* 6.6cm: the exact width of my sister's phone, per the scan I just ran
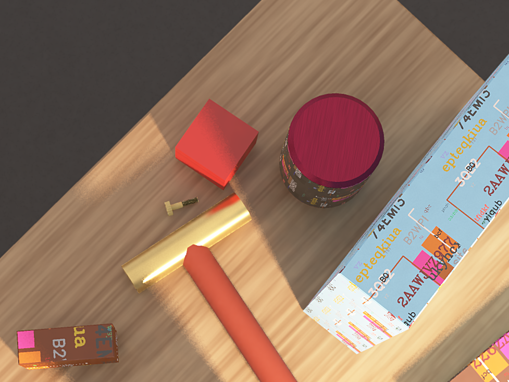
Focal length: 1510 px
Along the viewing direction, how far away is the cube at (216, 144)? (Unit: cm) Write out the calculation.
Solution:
True size ≈ 5.1 cm
Endpoints: (189, 126), (242, 162)
Apparent size = √((242 − 189)² + (162 − 126)²) = 64 px
Distance = focal length × true size ÷ apparent size = 1510 × 5.1 ÷ 64 = 120.3 cm
